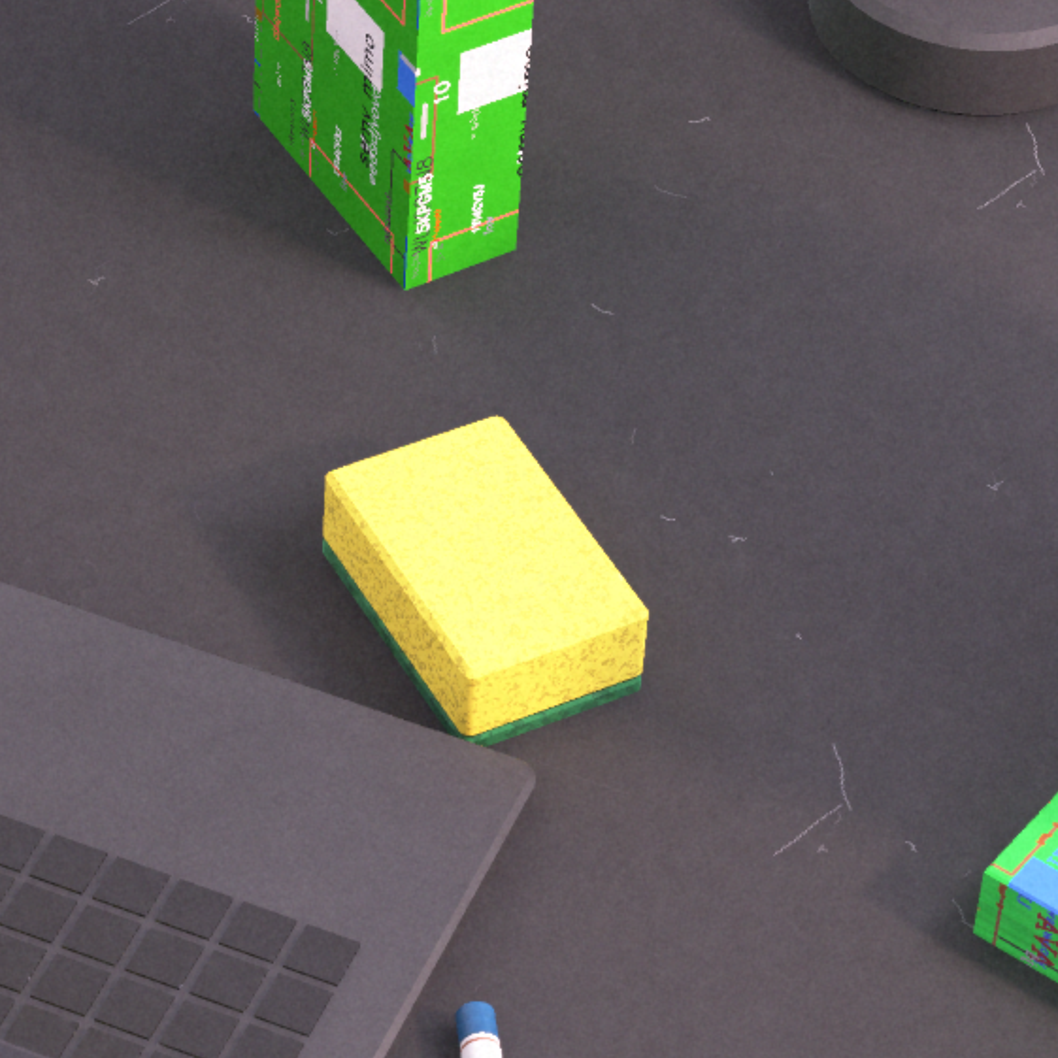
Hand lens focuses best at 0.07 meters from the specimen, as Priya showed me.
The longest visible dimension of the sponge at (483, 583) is 0.1 meters.
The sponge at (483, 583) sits 1.47 meters from the camera.
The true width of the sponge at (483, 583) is 0.07 meters.
